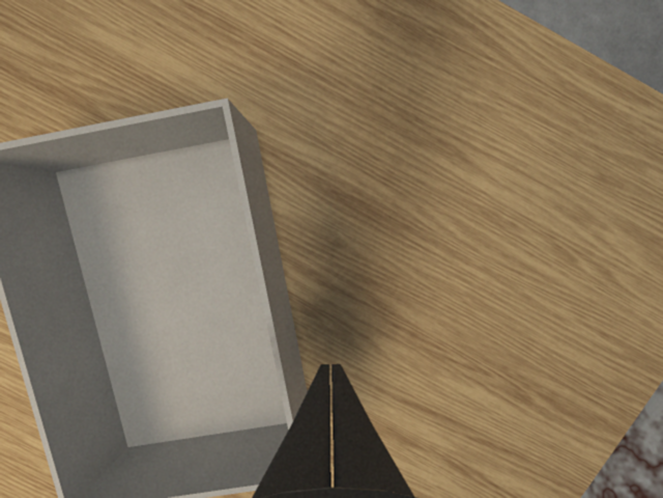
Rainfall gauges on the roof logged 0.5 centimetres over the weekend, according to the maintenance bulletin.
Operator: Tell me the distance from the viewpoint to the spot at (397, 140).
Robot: 24.8 centimetres
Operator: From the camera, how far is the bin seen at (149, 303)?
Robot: 26.4 centimetres
